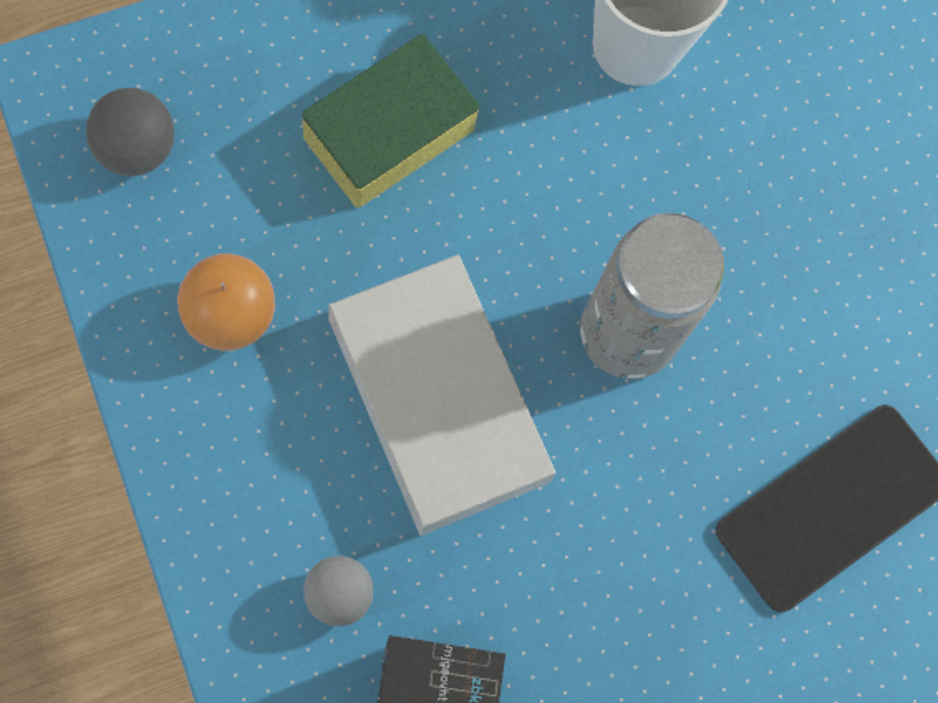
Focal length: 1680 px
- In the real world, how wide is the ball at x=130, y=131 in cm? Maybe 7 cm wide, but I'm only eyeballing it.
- 5 cm.
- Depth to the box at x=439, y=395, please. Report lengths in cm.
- 105 cm.
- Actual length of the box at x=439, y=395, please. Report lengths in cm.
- 16 cm.
